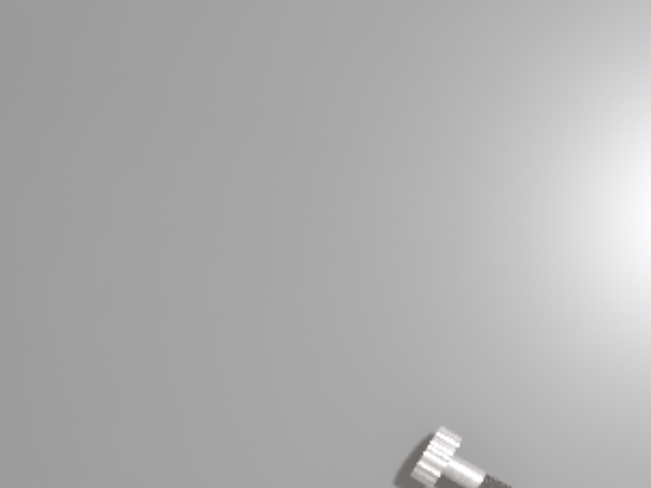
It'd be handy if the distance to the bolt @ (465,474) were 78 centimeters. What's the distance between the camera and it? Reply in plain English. Approximately 12.7 centimeters.
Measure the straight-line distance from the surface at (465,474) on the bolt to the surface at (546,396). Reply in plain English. About 2.5 centimeters apart.
